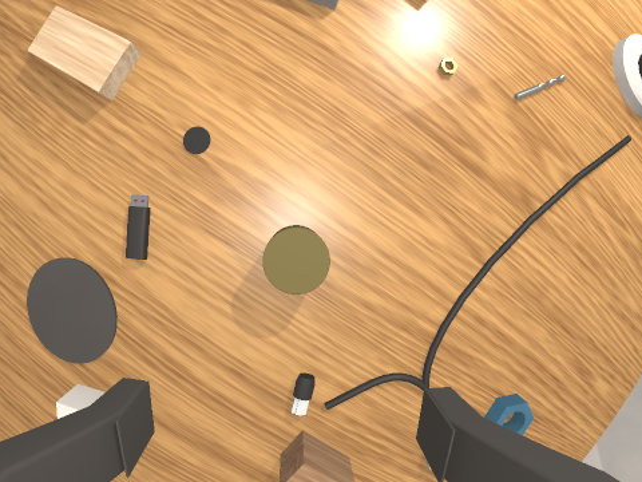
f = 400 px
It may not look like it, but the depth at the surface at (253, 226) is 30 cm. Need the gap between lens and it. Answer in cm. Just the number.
30
